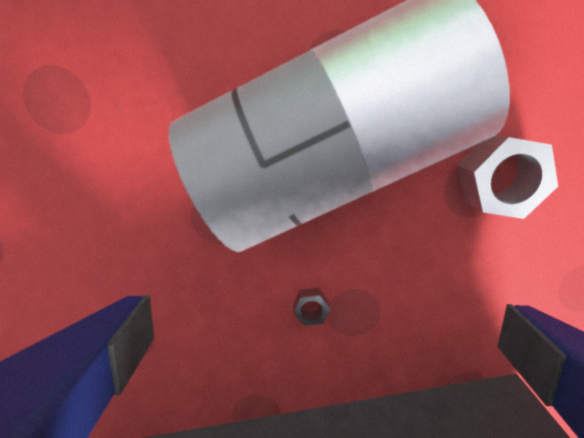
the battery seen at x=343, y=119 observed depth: 7 cm
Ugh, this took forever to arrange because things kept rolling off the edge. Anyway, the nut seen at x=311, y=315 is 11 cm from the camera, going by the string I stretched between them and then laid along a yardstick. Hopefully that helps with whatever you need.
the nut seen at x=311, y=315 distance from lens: 11 cm
